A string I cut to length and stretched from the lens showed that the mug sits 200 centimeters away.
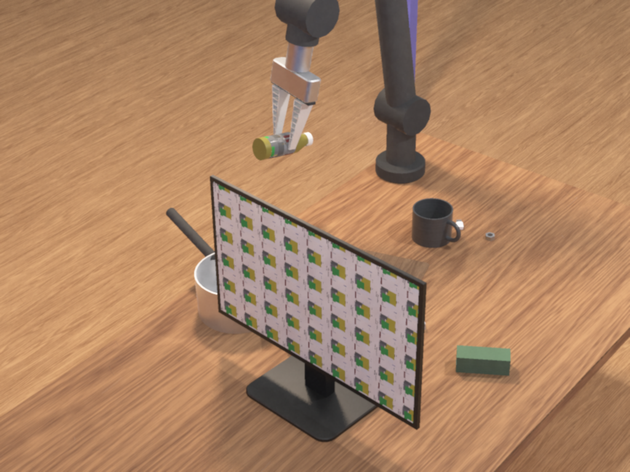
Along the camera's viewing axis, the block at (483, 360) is 175 centimeters out.
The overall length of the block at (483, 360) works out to 7 centimeters.
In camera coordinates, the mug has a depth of 200 centimeters.
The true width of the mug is 7 centimeters.
